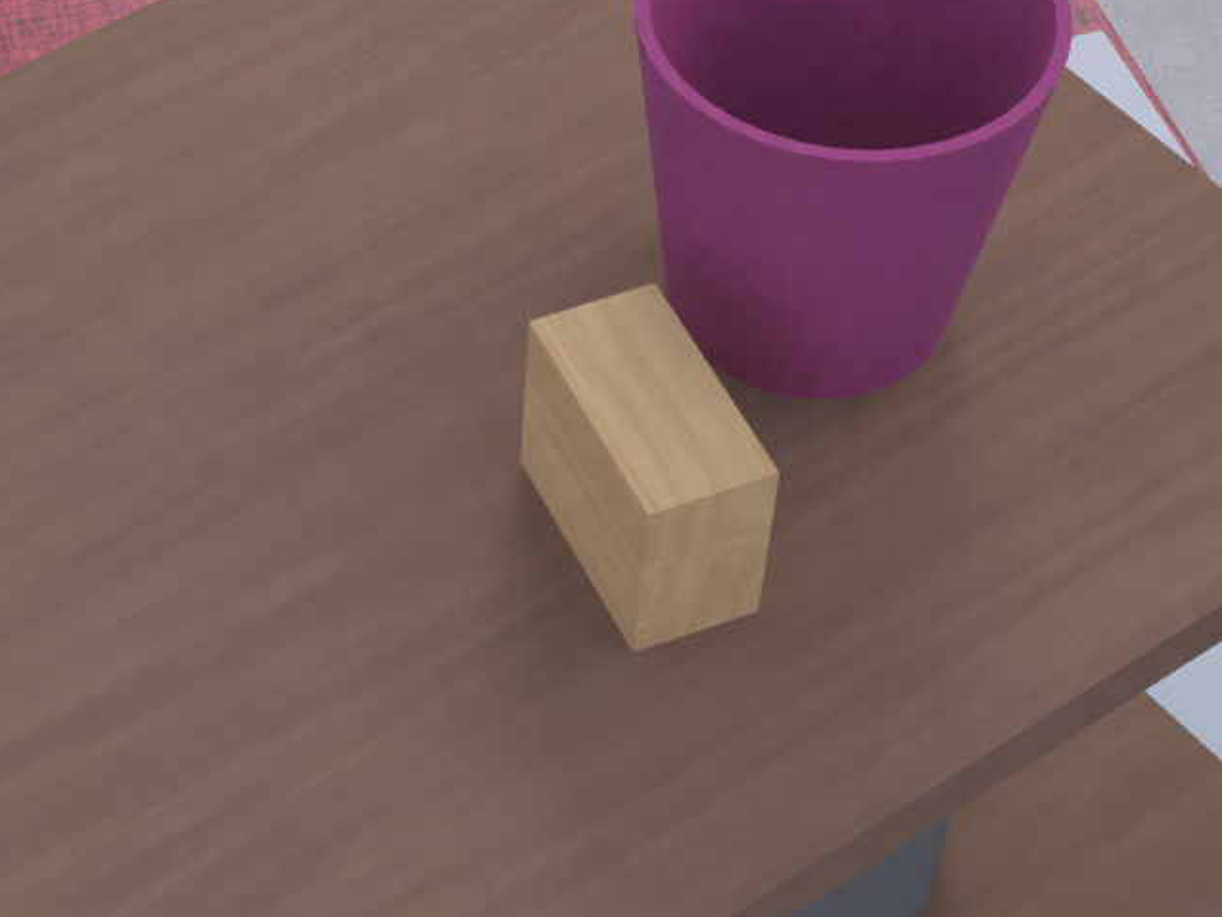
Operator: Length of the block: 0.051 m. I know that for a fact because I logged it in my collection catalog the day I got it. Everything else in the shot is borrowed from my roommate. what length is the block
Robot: That's given as 0.051 m.
